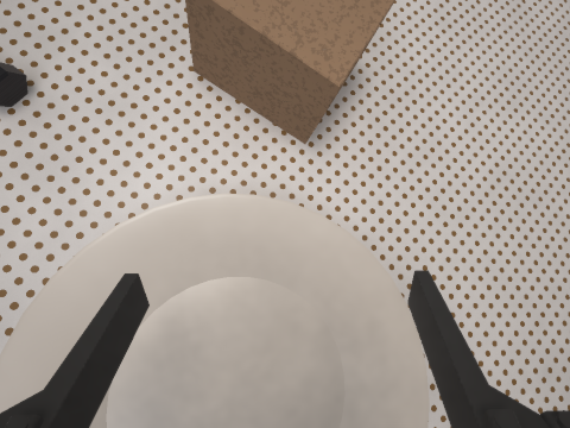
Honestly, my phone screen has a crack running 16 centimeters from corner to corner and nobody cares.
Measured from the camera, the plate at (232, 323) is 23.4 centimeters away.
